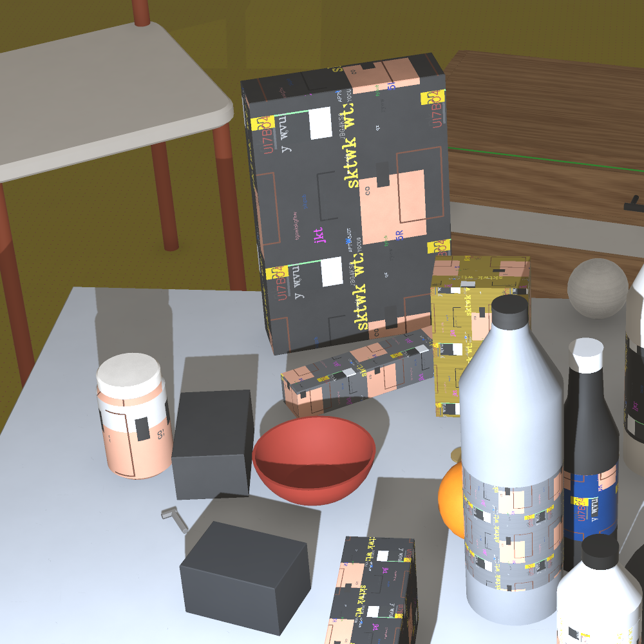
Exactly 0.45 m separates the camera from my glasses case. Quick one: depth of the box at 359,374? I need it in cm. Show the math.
Actual size ~ 16.6 cm
Edge pixels: (283, 399), (433, 351)
Size in the image = sqrt((433 - 283)**2 + (399 - 351)**2) = 157 px
Focal length ~ 1890 px
Distance = focal length * actual size / size in the image = 1890 * 16.6 / 157 = 199.8 cm
